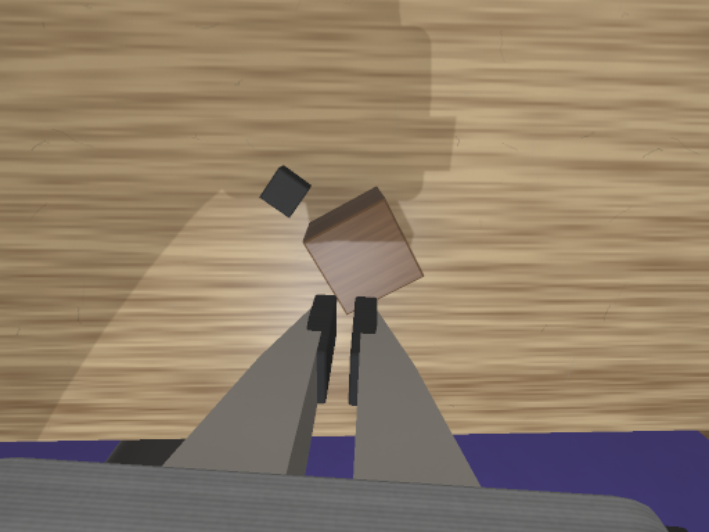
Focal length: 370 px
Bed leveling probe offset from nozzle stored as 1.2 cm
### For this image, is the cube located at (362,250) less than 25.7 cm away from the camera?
yes

